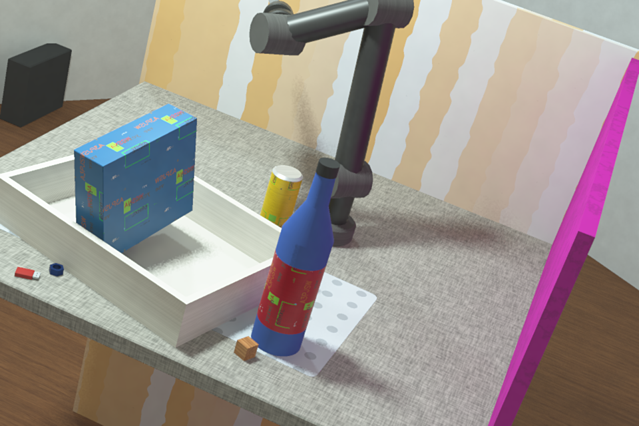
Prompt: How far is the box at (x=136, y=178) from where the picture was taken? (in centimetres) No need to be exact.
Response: 158

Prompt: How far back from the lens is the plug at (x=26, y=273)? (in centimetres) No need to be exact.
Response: 155

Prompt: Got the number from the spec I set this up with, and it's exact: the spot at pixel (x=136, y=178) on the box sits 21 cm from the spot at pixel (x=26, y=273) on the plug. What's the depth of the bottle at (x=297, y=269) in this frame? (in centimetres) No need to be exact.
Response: 147

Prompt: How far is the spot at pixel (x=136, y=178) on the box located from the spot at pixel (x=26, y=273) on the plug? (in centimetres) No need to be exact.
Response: 21

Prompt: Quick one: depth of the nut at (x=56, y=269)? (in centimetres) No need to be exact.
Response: 156

